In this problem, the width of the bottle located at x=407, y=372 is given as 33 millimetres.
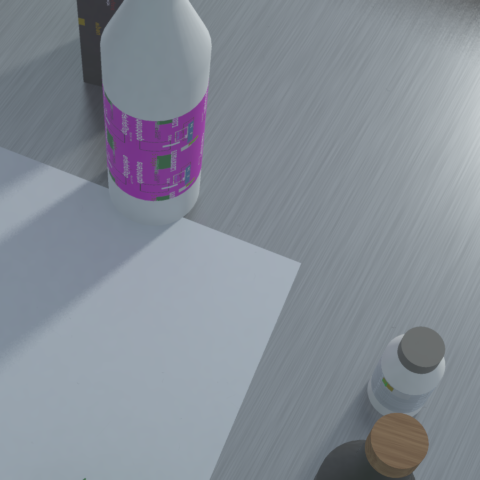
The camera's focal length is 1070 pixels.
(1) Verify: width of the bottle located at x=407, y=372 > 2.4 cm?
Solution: yes
